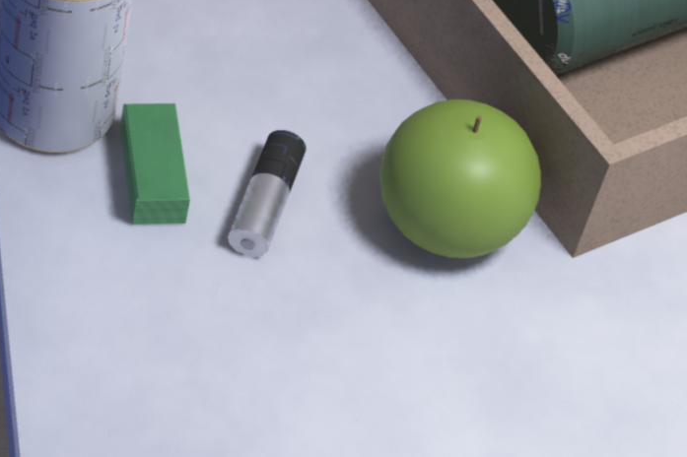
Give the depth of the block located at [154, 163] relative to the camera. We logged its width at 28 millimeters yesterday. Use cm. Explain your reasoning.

Actual span = 2.8 cm (your figure)
Edge pixels: (125, 167), (183, 159)
Span in the image = √((183 − 125)² + (167 − 159)²) = 59 px
Focal length ≈ 2260 px
Distance = focal length × actual span ÷ span in the image = 2260 × 2.8 ÷ 59 = 107.3 cm
